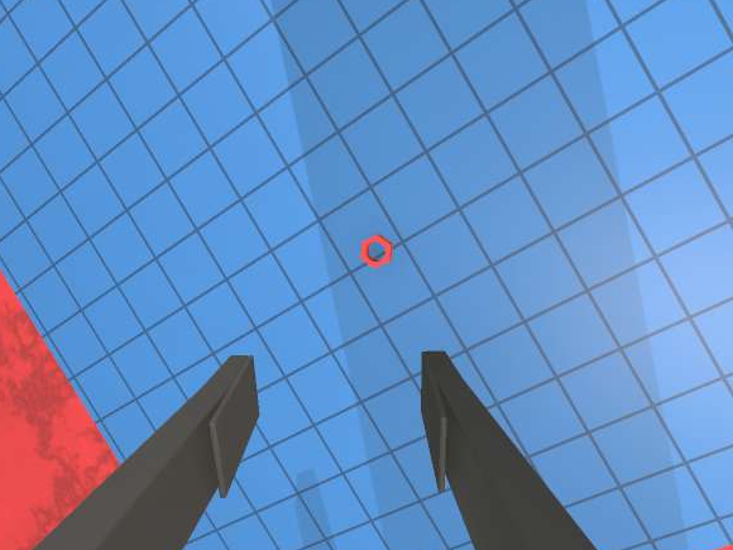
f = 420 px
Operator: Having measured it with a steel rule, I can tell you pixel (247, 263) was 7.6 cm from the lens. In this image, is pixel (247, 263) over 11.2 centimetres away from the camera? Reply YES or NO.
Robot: NO.
